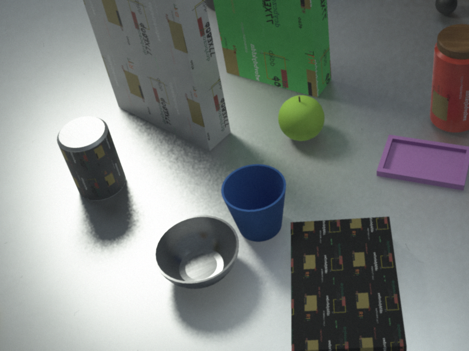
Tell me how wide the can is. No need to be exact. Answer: 7 centimeters
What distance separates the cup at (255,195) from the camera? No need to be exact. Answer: 101 centimeters
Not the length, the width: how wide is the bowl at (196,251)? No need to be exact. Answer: 11 centimeters
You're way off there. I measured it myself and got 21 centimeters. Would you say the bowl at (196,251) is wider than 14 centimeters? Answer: Yes
